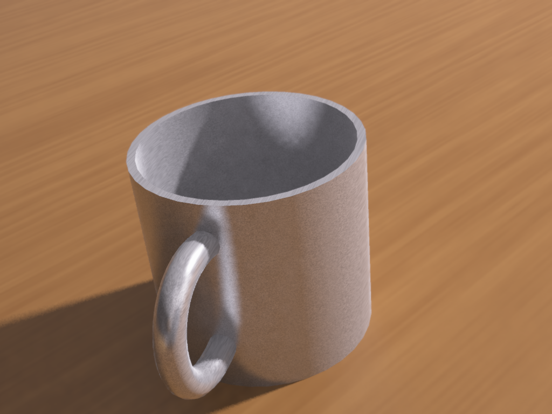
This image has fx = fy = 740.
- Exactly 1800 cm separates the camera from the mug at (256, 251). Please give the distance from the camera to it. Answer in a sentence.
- I think there's been a mix-up: it looks like 23.2 cm, not 1800 cm.
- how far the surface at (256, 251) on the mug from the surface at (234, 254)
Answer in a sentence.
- I get 0.7 cm.
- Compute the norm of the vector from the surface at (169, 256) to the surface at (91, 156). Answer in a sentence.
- That's roughly 20.1 cm.
